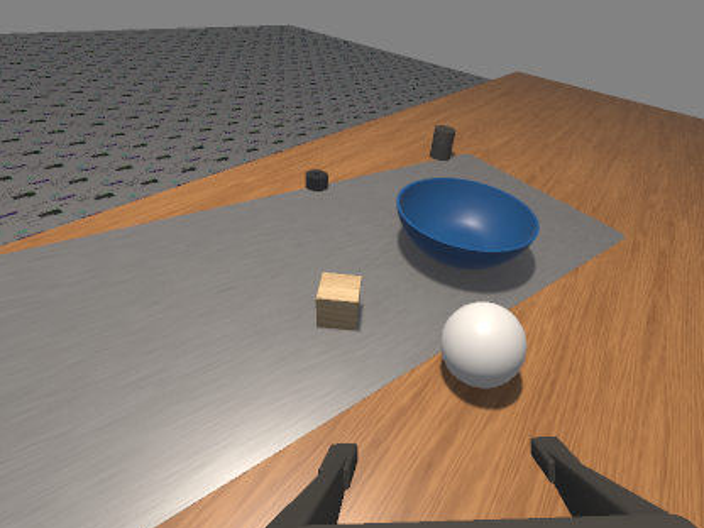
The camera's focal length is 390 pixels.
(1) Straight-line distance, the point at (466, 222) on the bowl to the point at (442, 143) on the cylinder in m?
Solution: Approximately 0.191 m.
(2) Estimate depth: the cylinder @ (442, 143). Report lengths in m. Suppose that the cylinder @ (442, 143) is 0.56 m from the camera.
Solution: 0.56 m.
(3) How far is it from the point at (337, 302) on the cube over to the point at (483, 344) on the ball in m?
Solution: Approximately 0.107 m.
